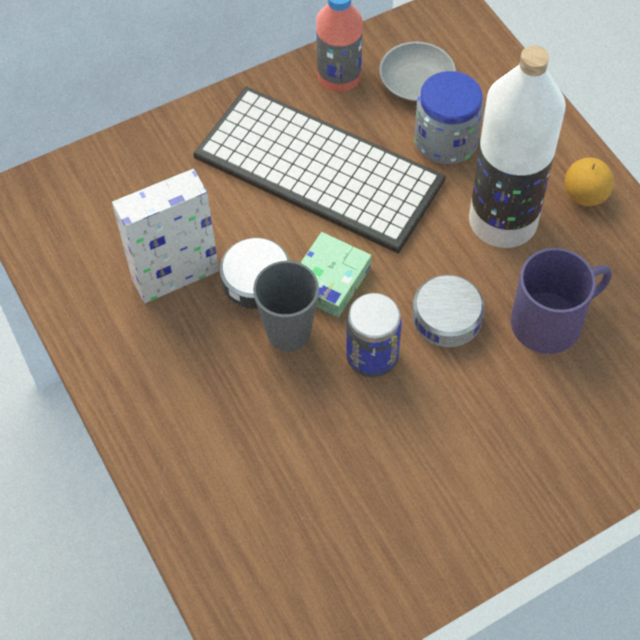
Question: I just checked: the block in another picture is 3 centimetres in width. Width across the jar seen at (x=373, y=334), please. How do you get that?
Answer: Distance from the camera ≈ 143.3 cm
Endpoints: (346, 334), (400, 334)
Apparent span = 400 − 346 = 54 px
Focal length ≈ 1270 px
True span = distance from the camera × apparent span ÷ focal length = 143.3 × 54 ÷ 1270 = 6.1 cm
